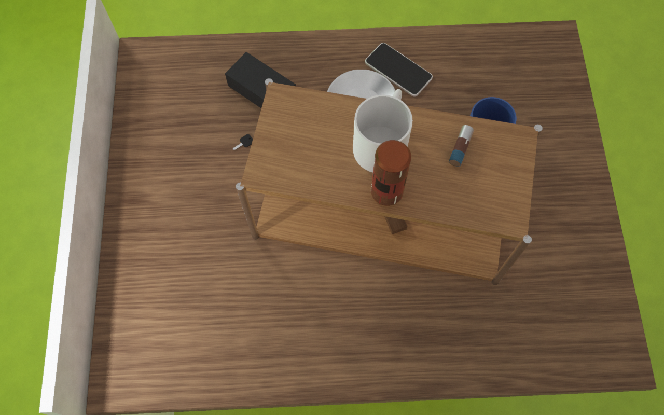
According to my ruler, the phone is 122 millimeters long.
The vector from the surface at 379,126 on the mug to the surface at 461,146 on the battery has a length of 124 millimeters.
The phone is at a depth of 1302 millimeters.
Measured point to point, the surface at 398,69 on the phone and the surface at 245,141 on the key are 322 millimeters apart.
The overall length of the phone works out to 122 millimeters.
